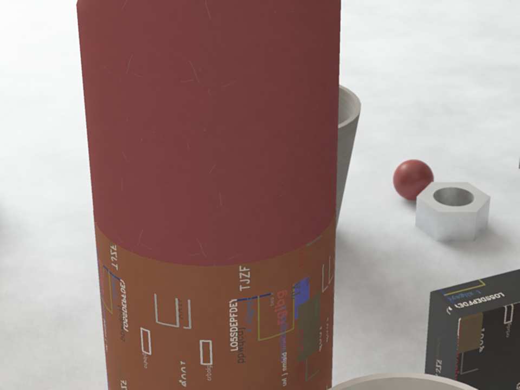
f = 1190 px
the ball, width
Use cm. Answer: I'd say 2.6 cm.
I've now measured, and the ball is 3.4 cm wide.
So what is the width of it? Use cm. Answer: 3.4 cm
